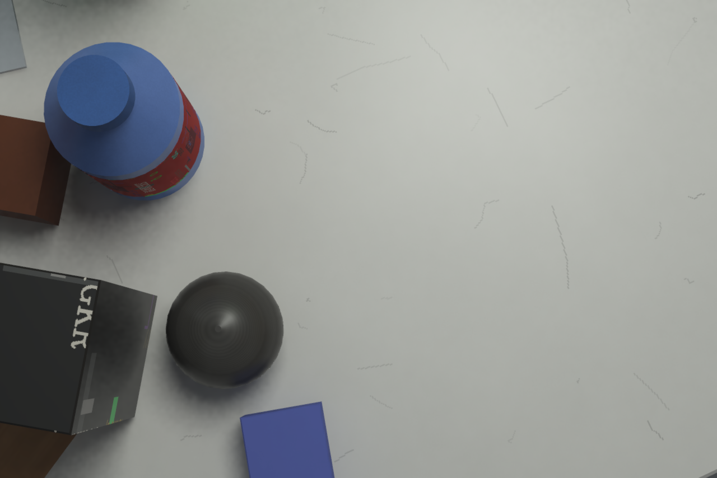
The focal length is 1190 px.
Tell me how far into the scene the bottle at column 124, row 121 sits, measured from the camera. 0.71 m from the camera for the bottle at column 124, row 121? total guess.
0.5 m
